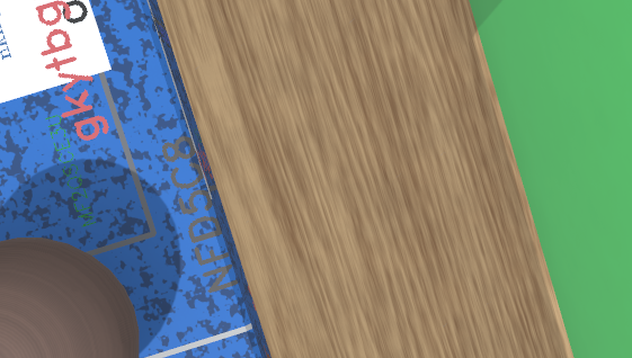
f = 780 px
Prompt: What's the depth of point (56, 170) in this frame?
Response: 10.7 inches

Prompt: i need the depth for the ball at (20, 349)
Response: 8.2 inches

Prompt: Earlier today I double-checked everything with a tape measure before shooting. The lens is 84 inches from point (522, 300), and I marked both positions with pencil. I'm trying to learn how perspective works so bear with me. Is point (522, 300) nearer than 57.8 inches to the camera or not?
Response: no

